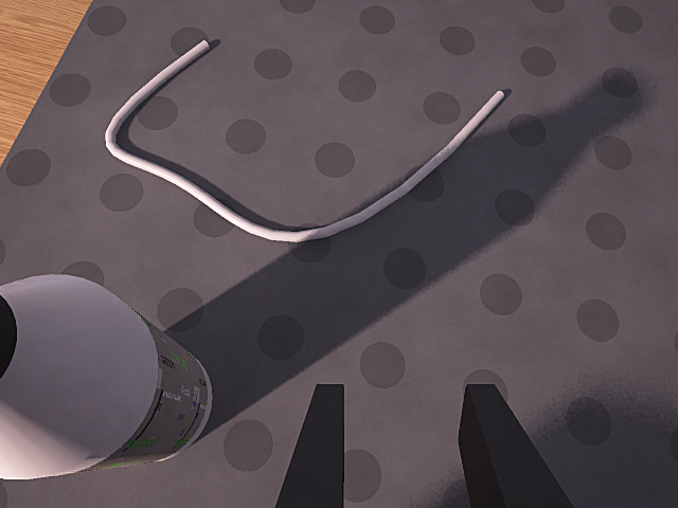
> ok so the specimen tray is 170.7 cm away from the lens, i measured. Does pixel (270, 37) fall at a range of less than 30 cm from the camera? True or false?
False.
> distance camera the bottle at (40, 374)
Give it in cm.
13 cm.
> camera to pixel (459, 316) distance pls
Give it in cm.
Roughly 30.7 cm.
